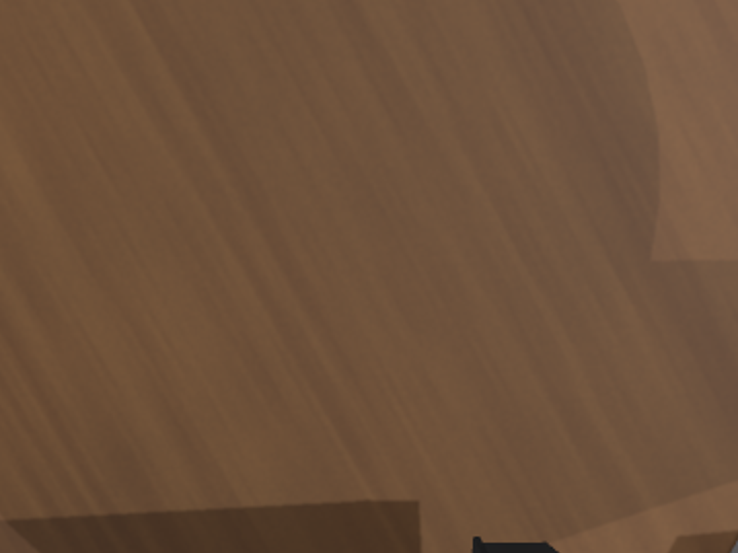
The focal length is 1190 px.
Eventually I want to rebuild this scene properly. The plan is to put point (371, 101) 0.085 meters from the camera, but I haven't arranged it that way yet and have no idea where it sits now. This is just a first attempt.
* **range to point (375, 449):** 0.145 meters
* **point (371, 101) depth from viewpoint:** 0.137 meters
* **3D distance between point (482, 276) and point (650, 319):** 0.02 meters
